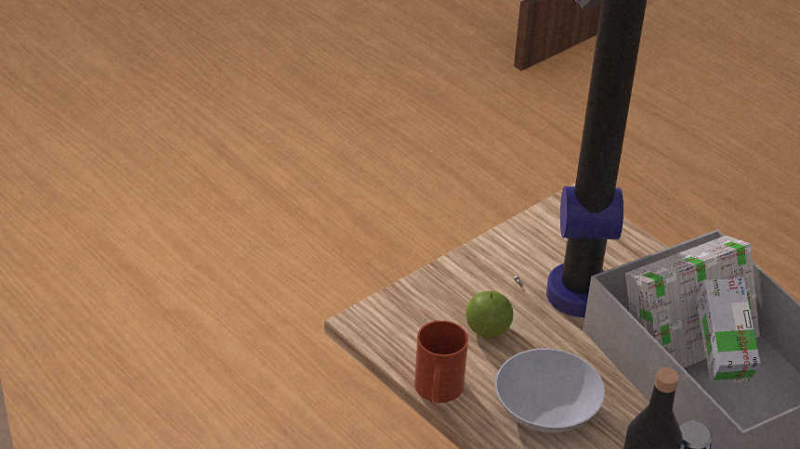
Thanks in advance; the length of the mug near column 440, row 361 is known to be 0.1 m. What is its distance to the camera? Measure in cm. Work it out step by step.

Actual size ≈ 10.0 cm, as given
Endpoints: (437, 402), (444, 321)
Size in the image = √((444 - 437)² + (402 - 321)²) = 81 px
Focal length ≈ 1490 px
Depth = focal length × actual size / size in the image = 1490 × 10.0 / 81 = 184.0 cm
